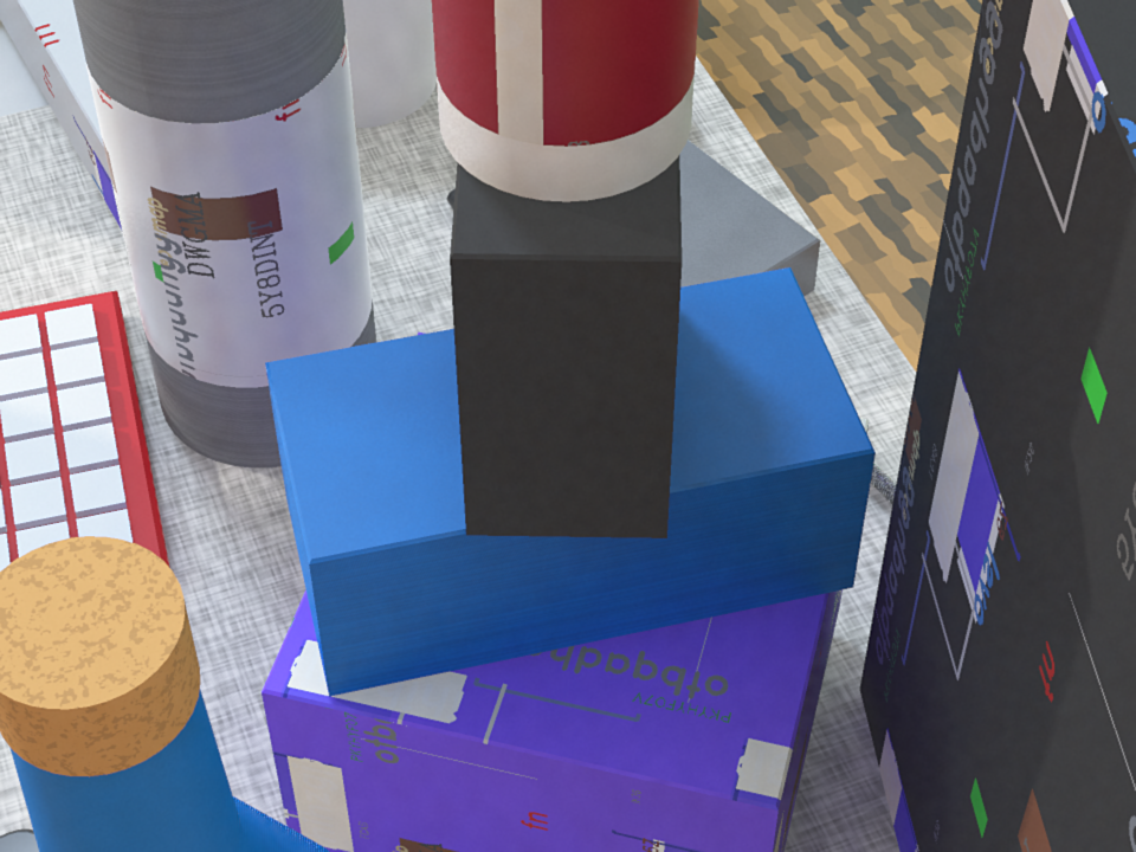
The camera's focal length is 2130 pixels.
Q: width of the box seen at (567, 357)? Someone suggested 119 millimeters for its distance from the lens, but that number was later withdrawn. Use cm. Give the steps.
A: Distance: about 44.7 cm
Opposite edges: (455, 352), (676, 347)
Span in the image = sqrt((676 - 455)^2 + (352 - 347)^2) = 221 px
True span = distance * span in the image / focal length = 44.7 * 221 / 2130 = 4.6 cm
